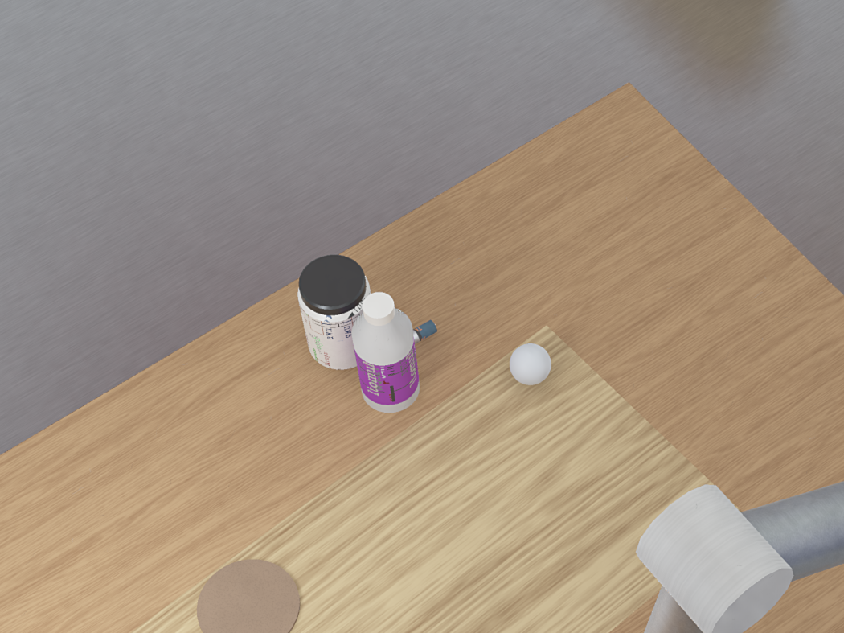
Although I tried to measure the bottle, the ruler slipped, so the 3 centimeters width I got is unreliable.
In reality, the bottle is 6 centimeters wide.
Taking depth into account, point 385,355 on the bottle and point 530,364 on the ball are 16 centimeters apart.
